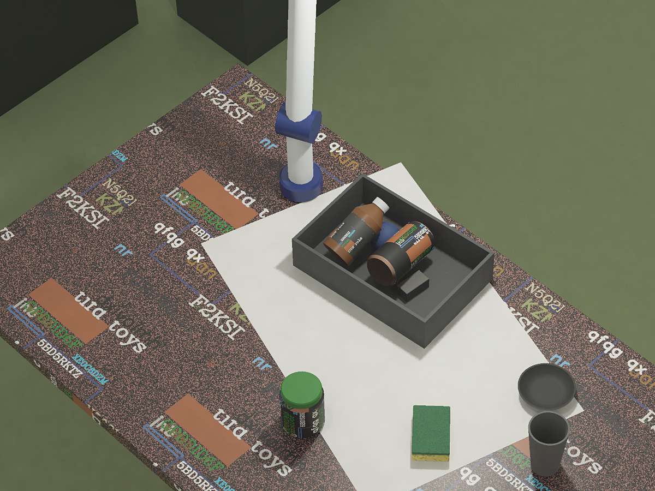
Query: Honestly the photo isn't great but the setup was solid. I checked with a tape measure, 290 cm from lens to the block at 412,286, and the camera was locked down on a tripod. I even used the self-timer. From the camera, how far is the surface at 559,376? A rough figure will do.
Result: It's 281 cm away.
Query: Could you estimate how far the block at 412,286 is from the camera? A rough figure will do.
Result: The stated value is 290 cm.
